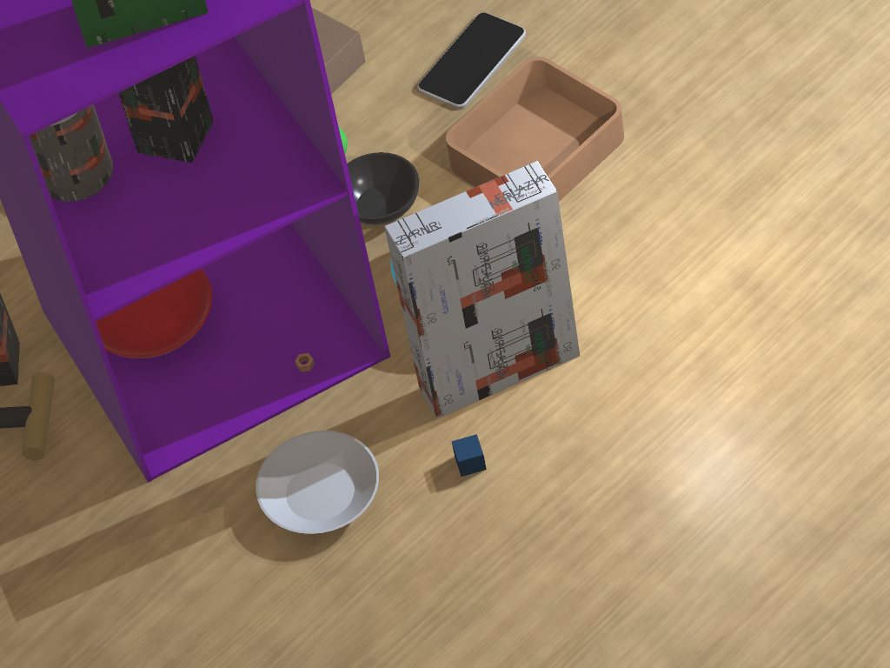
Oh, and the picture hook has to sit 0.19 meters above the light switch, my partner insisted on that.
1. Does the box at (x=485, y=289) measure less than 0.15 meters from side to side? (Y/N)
N.
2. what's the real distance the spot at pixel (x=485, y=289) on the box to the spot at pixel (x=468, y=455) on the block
~0.2 meters.
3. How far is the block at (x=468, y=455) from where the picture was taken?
~3.19 meters.
